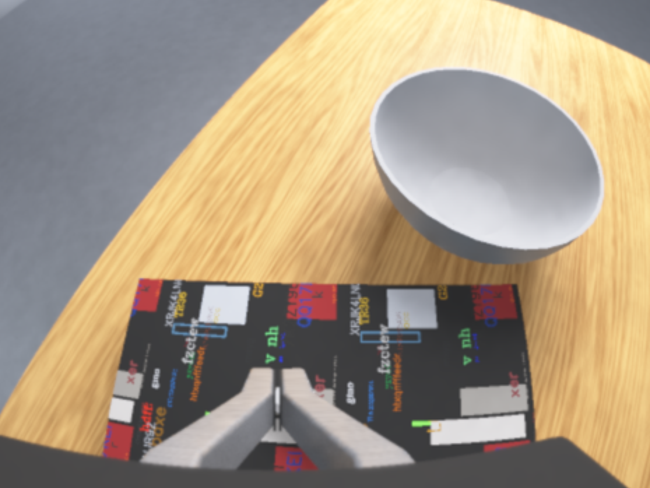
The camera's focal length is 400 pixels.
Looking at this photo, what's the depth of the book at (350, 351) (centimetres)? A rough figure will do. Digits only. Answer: 21
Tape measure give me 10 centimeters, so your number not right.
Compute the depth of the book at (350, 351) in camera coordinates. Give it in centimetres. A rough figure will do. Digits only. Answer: 10
